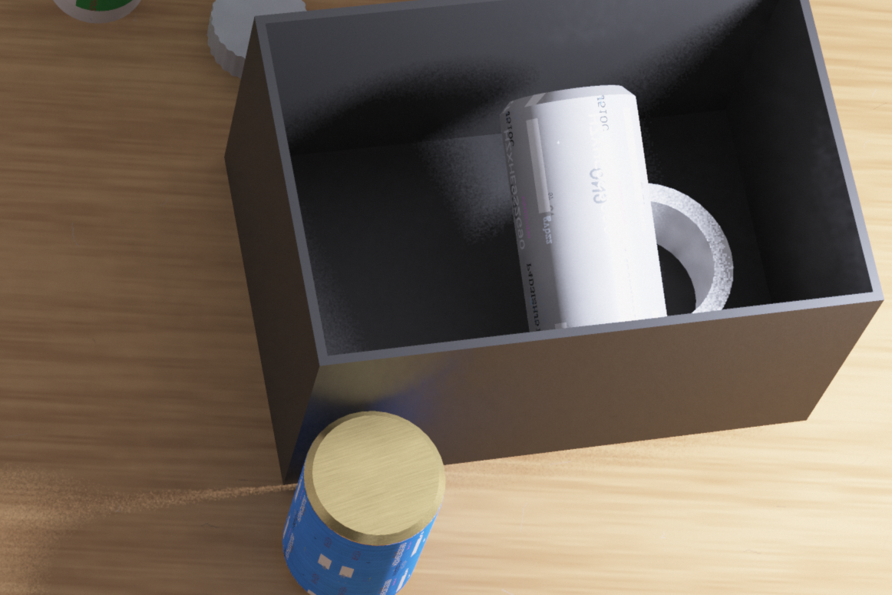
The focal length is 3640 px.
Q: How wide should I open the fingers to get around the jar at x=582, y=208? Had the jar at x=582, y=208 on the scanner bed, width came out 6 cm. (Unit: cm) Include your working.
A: Actual size: about 6.0 cm (from the question)
There's nothing to calculate: the width is 6.0 cm.
